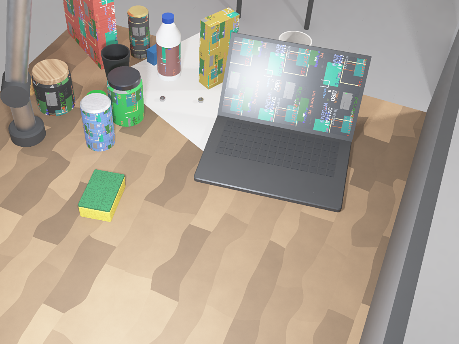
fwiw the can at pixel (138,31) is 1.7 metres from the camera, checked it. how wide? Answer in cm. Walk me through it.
Distance ≈ 170.0 cm (given)
Edges: (129, 32), (149, 31)
Size in the image = √((149 − 129)² + (32 − 31)²) = 20 px
Focal length ≈ 600 px
Physical size = distance × size in the image ÷ focal length = 170.0 × 20 ÷ 600 = 5.7 cm
